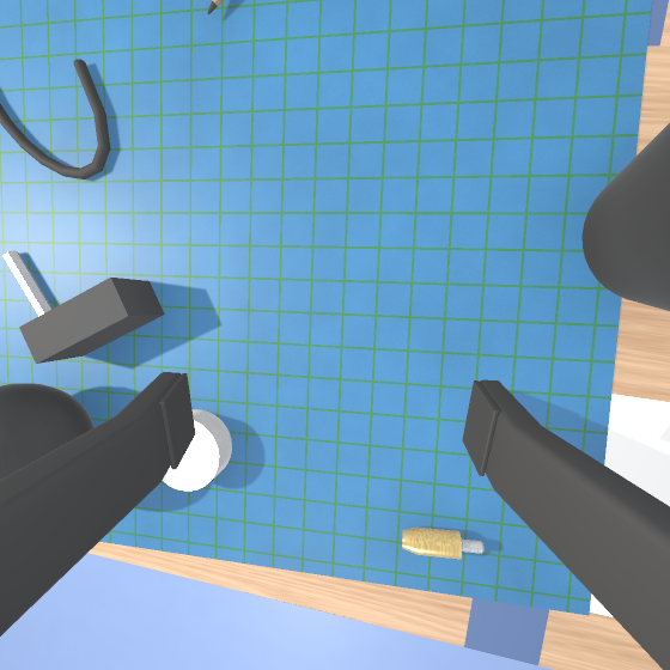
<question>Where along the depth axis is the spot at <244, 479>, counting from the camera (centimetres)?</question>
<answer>I'd say 20.9 centimetres.</answer>
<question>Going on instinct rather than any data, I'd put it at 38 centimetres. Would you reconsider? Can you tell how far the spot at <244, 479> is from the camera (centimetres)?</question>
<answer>20.9 centimetres.</answer>
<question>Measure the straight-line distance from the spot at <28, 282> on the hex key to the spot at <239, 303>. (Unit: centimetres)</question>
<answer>Looks like 12.4 centimetres.</answer>
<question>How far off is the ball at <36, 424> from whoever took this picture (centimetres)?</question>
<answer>About 17.4 centimetres from the camera.</answer>
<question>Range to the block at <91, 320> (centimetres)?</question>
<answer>The block at <91, 320> sits about 18.4 centimetres away.</answer>
